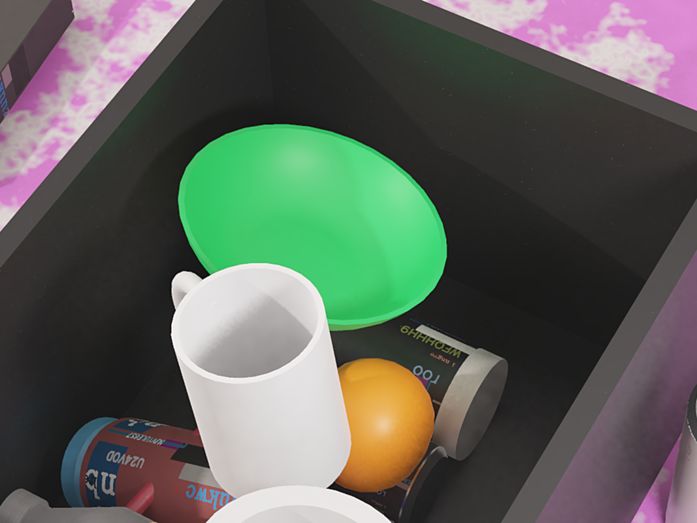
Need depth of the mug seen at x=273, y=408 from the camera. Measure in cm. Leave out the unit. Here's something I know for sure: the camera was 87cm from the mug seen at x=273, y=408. 87
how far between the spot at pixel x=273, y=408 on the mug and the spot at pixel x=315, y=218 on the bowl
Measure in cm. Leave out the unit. 18
